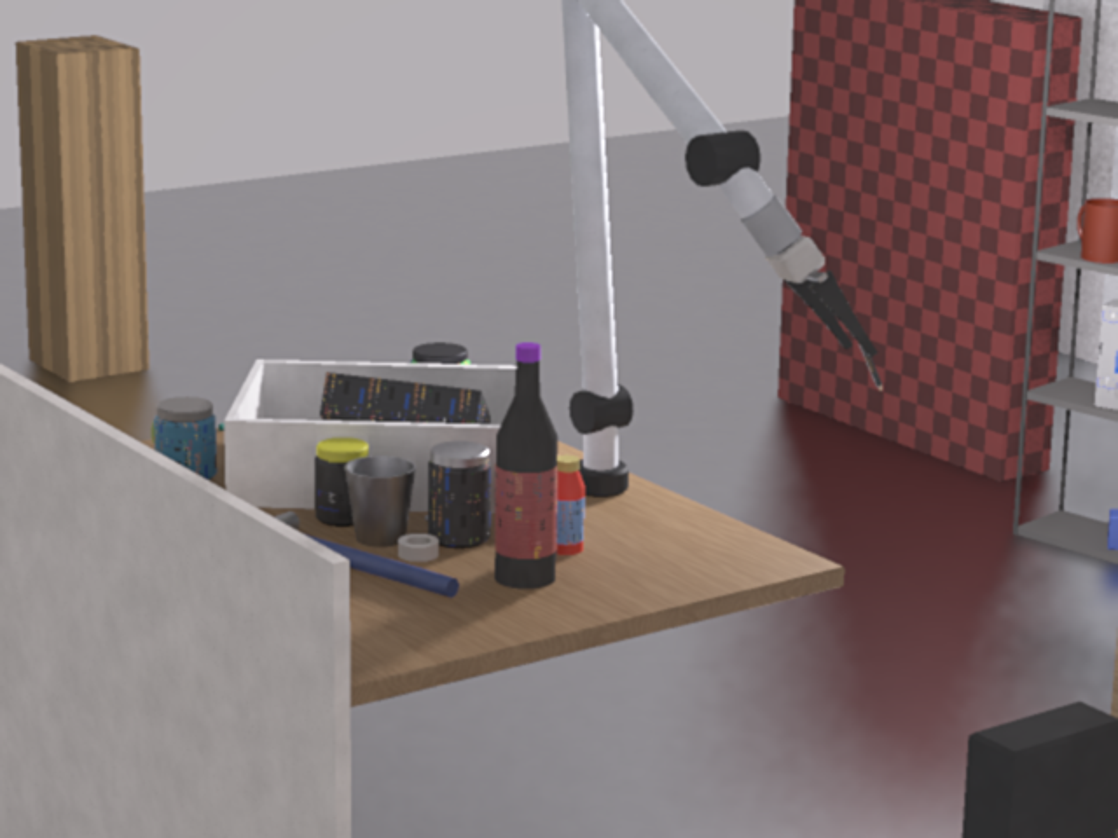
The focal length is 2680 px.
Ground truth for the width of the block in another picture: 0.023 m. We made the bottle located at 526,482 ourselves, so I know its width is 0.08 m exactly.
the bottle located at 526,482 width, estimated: 0.08 m
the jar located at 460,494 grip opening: 0.09 m
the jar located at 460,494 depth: 3.76 m
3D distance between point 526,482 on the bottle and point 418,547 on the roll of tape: 0.23 m
